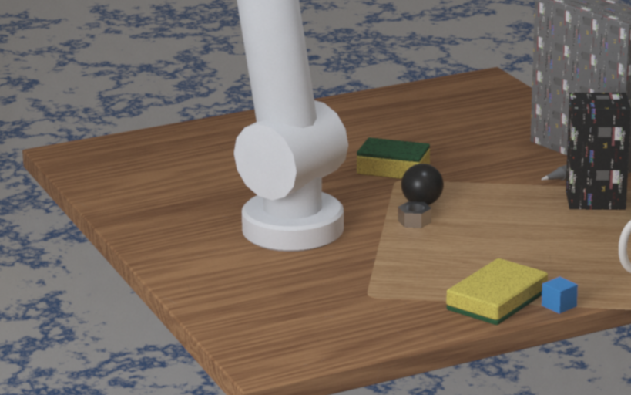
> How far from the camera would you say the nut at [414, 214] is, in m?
2.67 m.
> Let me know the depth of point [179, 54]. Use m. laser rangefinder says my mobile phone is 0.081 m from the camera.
5.69 m.
